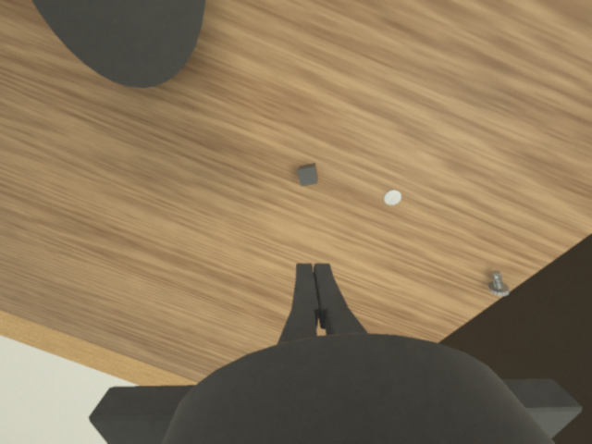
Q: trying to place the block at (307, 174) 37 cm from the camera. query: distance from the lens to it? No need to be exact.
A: about 22 cm
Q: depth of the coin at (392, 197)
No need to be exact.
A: about 23 cm
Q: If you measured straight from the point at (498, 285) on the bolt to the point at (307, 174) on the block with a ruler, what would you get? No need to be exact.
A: about 27 cm
